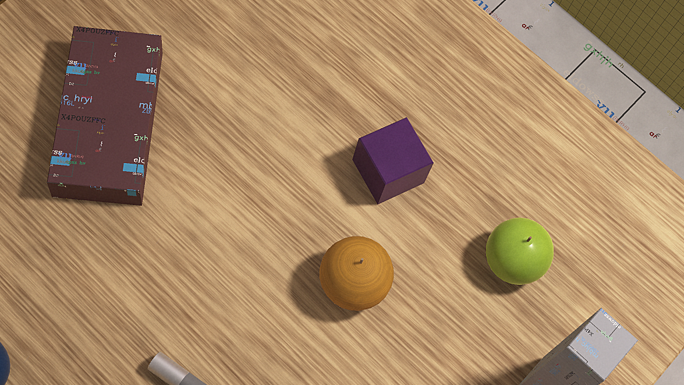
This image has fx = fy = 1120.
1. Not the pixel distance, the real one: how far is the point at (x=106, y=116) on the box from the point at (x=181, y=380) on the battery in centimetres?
28.2 cm
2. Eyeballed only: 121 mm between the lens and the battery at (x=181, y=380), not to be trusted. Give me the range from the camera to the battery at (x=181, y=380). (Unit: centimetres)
107.6 cm
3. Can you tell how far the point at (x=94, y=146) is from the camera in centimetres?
113.4 cm
